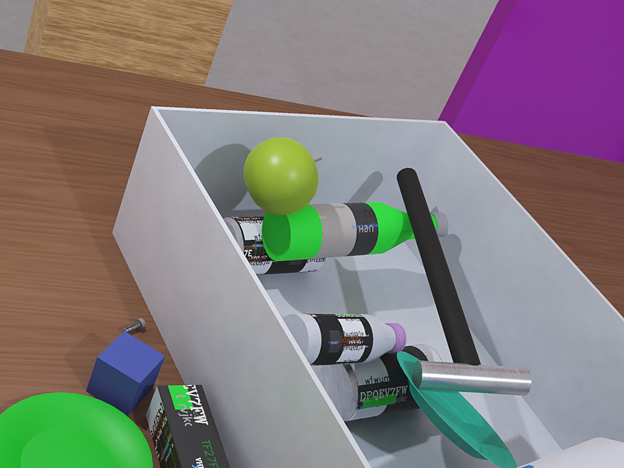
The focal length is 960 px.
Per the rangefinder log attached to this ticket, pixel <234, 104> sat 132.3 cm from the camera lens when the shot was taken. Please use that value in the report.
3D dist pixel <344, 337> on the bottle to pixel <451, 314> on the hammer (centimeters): 12.4
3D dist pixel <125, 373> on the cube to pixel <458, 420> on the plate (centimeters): 30.6
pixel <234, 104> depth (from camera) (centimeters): 132.3
